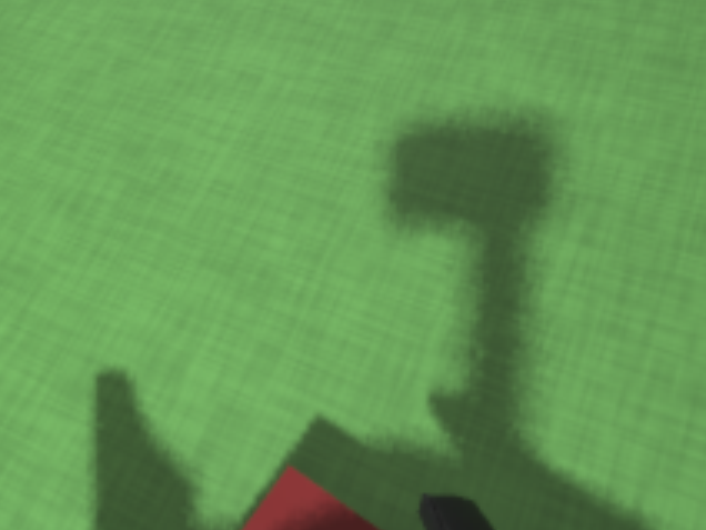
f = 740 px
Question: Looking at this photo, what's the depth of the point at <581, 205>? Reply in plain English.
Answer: 9 inches or so.

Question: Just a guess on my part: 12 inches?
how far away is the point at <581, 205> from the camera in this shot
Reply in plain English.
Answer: Close to 9 inches.

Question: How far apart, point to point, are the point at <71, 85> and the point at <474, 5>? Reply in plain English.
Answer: Roughly 5.4 inches.

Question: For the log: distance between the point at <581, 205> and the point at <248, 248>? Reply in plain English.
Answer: About 3.6 inches, straight-line.

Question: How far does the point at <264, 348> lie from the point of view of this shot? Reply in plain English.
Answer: I'd estimate 7.9 inches.

